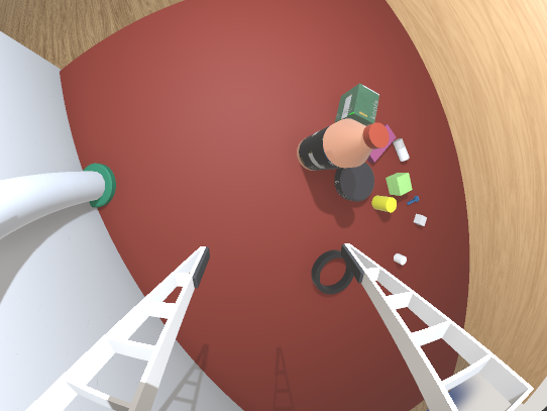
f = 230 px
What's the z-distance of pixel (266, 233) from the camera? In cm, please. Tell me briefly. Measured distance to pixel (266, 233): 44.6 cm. 44.6 cm.
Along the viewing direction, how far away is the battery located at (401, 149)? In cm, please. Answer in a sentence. It's 46.3 cm away.
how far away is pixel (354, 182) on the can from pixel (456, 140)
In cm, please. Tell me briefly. Straight line: 58.6 cm.
